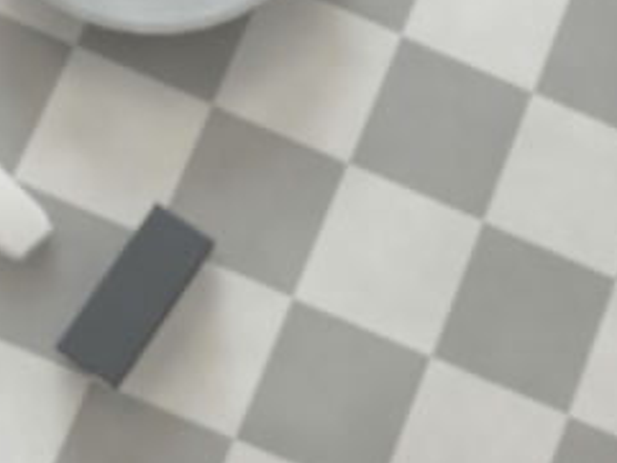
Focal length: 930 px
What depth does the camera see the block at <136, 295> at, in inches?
10.7 inches

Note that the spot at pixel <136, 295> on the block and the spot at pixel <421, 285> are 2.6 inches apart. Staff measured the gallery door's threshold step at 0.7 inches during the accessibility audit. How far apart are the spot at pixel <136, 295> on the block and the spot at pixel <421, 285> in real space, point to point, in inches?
2.6 inches

